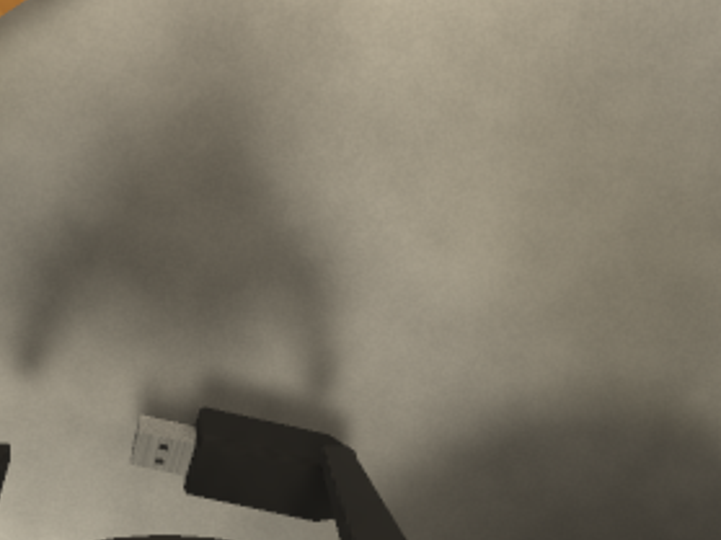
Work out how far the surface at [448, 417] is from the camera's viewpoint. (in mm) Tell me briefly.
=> The surface at [448, 417] sits about 193 mm away.
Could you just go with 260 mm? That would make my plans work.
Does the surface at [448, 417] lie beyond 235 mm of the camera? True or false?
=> False.
